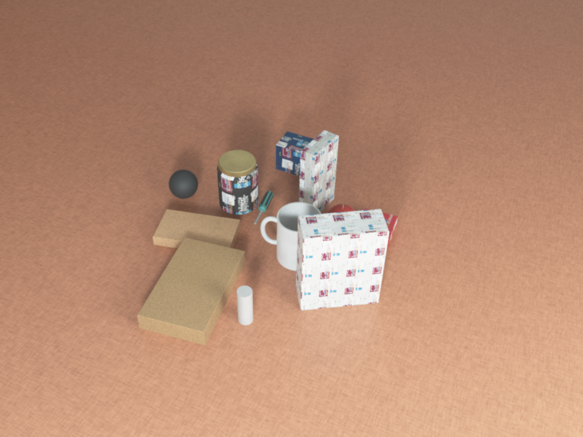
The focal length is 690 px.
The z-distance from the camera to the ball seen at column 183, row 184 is 5.1 ft.
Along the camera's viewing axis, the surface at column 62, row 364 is 4.1 ft out.
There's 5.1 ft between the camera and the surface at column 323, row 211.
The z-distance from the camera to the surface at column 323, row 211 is 5.1 ft.
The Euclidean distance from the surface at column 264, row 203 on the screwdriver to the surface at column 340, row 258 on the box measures 1.1 ft.
